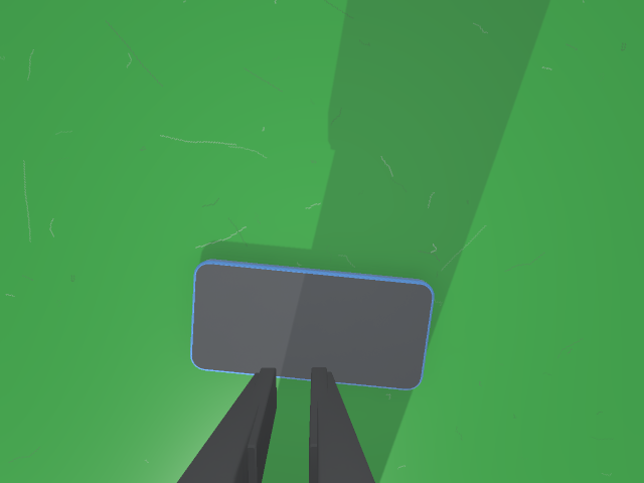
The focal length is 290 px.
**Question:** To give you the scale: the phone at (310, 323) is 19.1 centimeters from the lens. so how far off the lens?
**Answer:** 19.1 centimeters

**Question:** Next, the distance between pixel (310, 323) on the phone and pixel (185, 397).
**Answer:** about 10.7 centimeters

